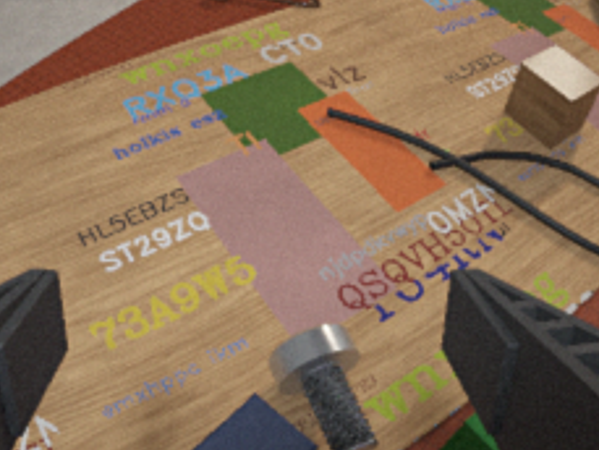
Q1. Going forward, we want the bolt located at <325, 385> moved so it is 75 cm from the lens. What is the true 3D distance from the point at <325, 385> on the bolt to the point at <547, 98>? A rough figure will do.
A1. 24 cm

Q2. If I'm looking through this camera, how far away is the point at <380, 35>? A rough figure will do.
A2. 44 cm

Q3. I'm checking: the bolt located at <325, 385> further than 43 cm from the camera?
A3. nope

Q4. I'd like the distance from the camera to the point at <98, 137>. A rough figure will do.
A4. 36 cm

